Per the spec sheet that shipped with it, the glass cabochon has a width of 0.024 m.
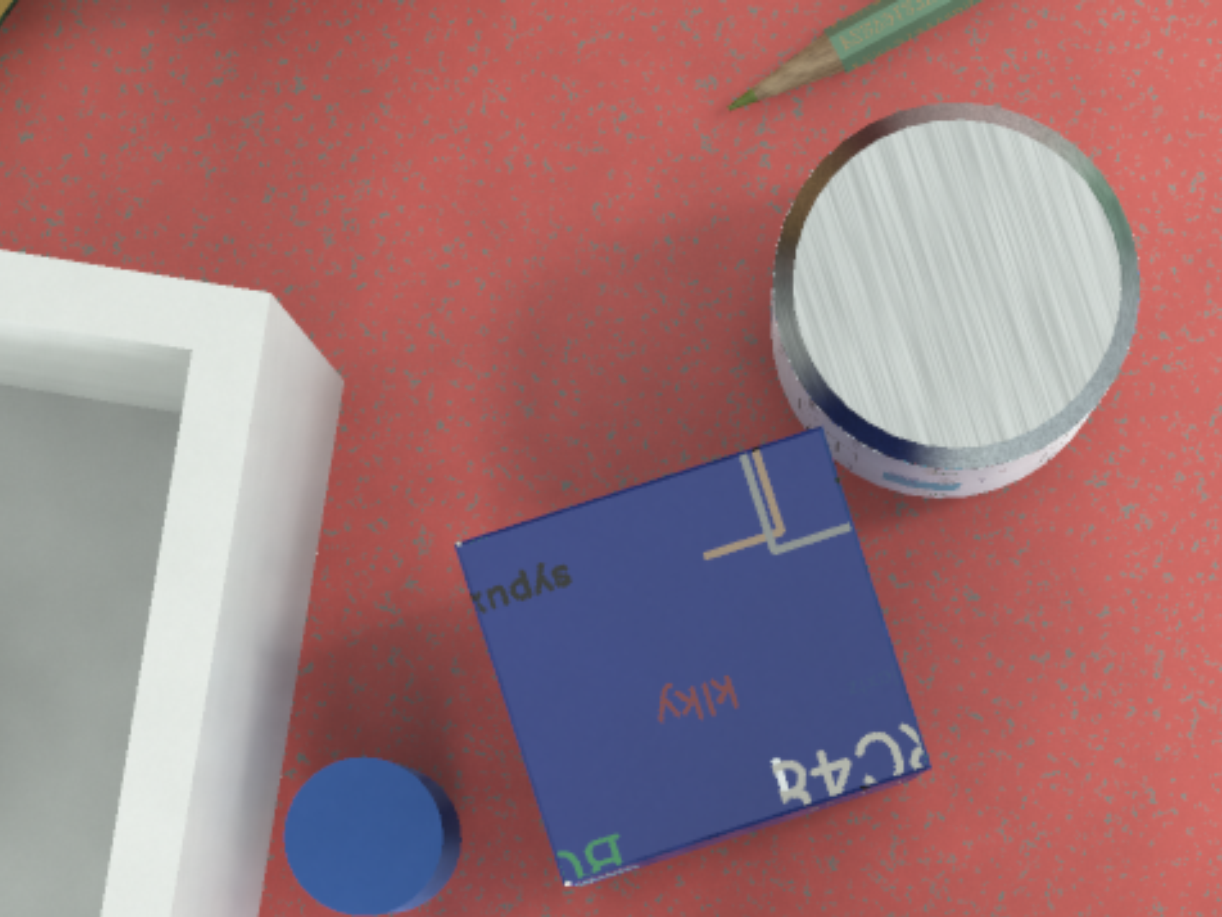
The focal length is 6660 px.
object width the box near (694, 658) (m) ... 0.07
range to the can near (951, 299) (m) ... 1.34
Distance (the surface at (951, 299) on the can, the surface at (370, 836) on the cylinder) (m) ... 0.16
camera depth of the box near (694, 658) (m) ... 1.26
